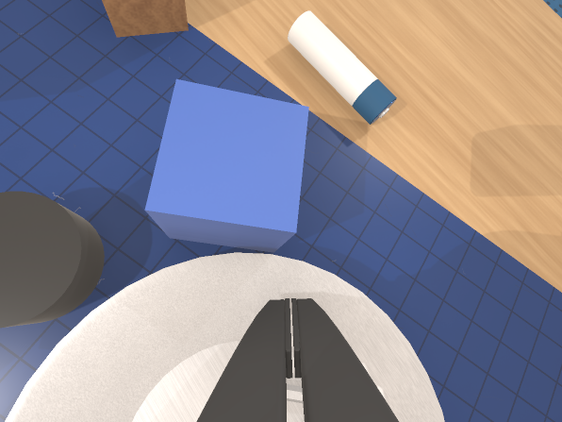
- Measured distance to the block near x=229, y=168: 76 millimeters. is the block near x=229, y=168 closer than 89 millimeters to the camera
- yes
